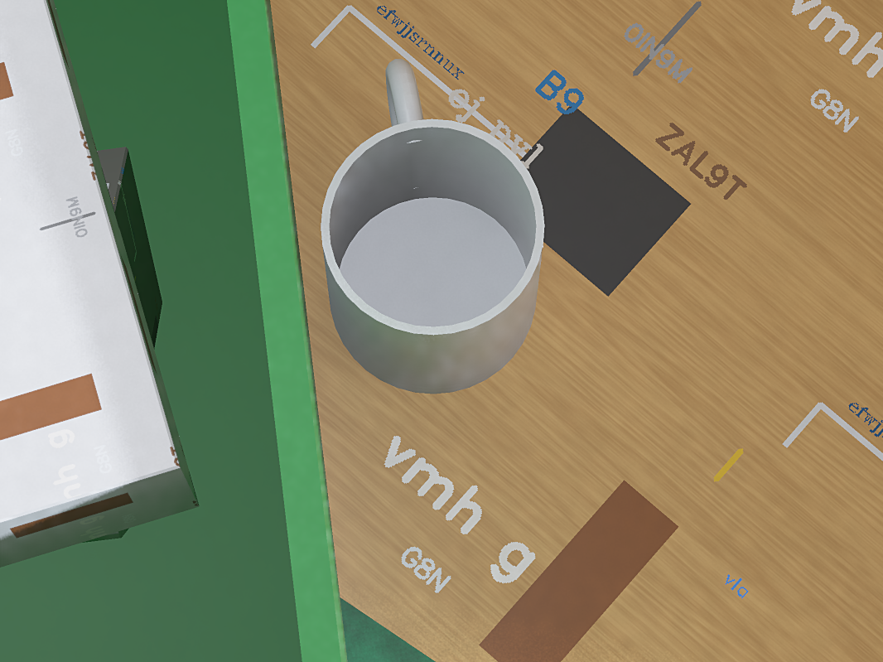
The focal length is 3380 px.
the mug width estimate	0.08 m
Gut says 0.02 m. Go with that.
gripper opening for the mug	0.08 m
